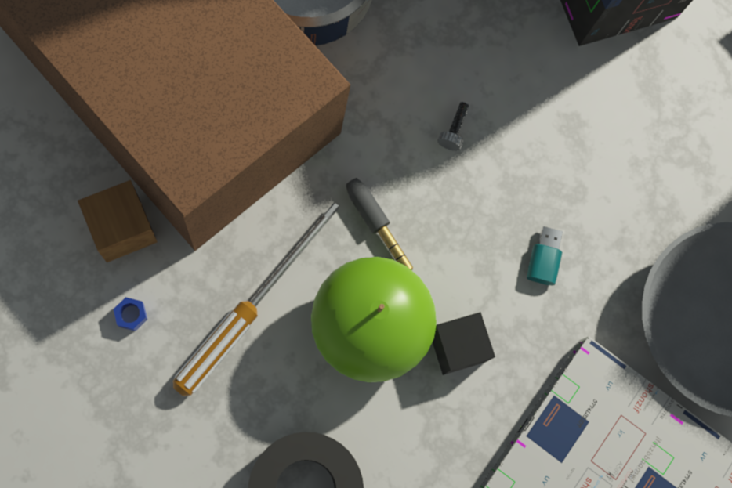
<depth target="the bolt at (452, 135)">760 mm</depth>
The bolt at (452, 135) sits 760 mm from the camera.
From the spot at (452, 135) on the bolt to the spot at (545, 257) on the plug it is 118 mm.
